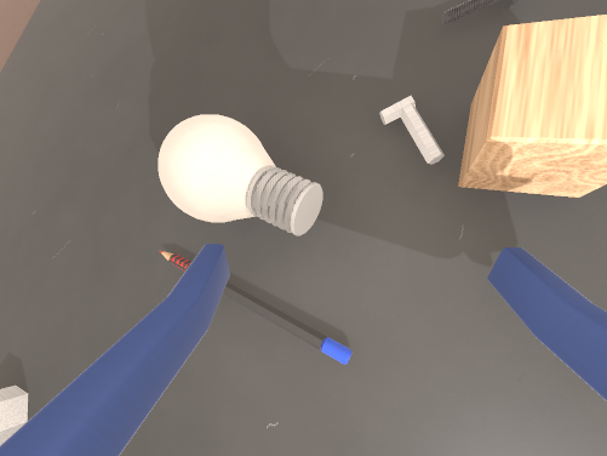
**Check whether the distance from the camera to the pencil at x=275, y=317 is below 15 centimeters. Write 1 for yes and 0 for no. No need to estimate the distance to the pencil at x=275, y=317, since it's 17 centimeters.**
0

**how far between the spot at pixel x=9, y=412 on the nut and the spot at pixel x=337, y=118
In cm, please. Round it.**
approximately 40 centimeters

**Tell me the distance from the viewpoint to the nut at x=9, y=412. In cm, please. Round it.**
approximately 23 centimeters

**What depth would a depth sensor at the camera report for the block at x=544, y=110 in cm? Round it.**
approximately 10 centimeters

